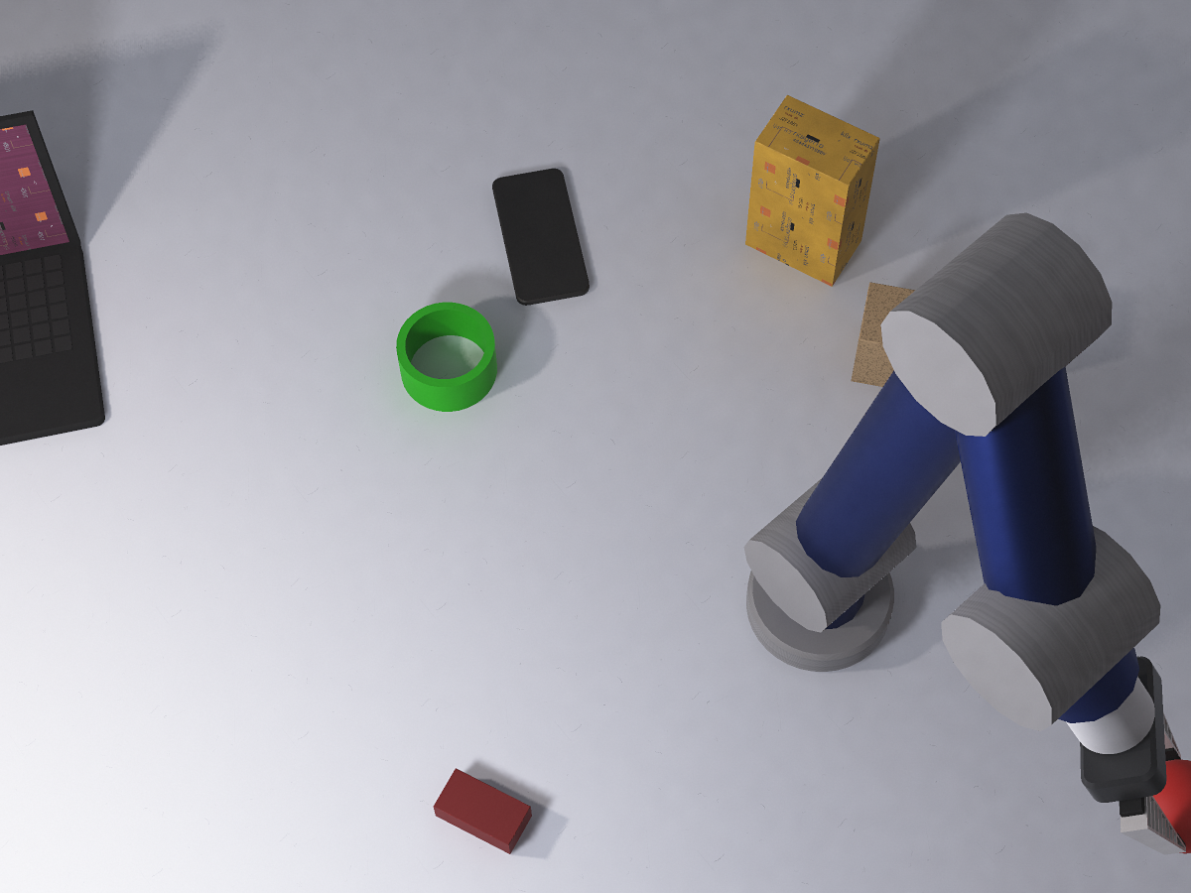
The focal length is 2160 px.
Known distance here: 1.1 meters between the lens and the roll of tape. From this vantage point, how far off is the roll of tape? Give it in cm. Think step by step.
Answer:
Distance from the camera = 110.0 cm (from the question)
So the depth is 110.0 cm.
